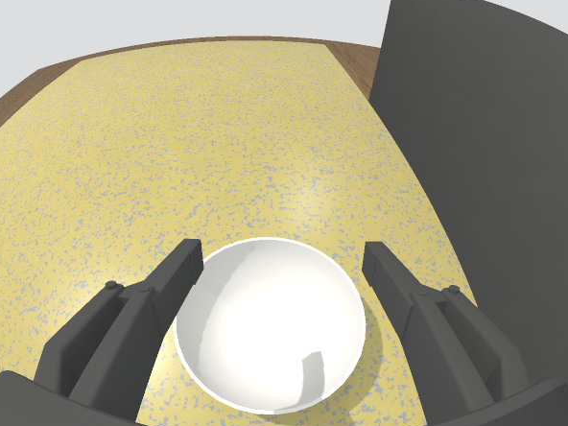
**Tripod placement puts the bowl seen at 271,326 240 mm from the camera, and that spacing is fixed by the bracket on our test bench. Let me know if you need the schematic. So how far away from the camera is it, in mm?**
240 mm

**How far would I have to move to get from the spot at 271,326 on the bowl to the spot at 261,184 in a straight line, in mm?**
roughly 196 mm

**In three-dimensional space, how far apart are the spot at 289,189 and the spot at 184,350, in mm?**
roughly 244 mm

